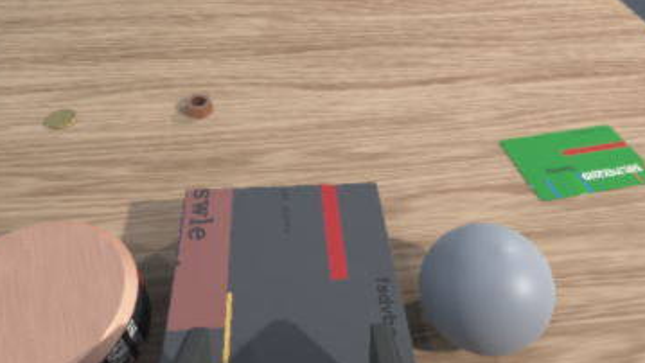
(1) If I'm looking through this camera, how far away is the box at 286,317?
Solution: 194mm
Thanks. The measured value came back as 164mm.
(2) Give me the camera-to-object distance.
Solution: 164mm
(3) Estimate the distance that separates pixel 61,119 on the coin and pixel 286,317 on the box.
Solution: 187mm
